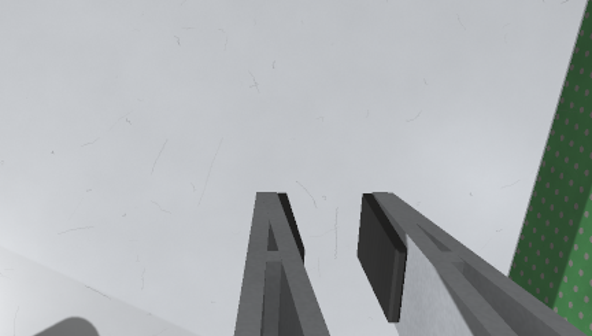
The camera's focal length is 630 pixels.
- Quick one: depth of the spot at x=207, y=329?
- 0.333 m
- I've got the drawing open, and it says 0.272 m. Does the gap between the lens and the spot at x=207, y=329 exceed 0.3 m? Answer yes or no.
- no
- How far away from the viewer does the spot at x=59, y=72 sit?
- 0.223 m
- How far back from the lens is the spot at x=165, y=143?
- 0.239 m
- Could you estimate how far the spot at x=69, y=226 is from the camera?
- 0.246 m
